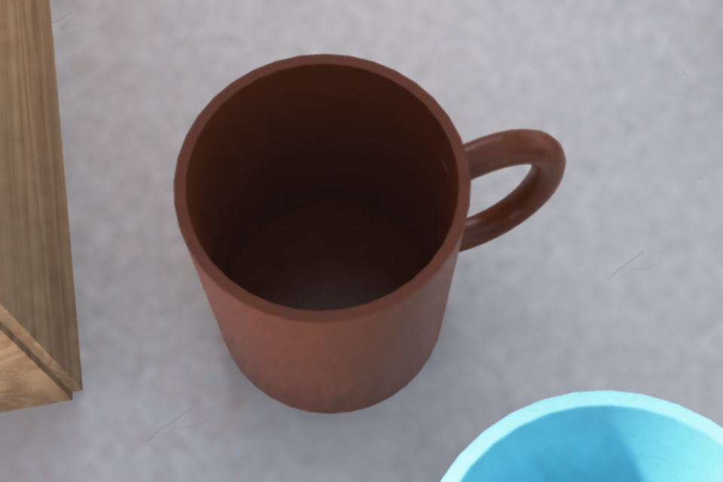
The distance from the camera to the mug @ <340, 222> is 0.36 meters.
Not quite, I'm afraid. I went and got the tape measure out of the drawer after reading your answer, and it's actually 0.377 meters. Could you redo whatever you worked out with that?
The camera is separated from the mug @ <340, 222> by 0.377 meters.
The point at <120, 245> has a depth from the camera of 0.378 meters.
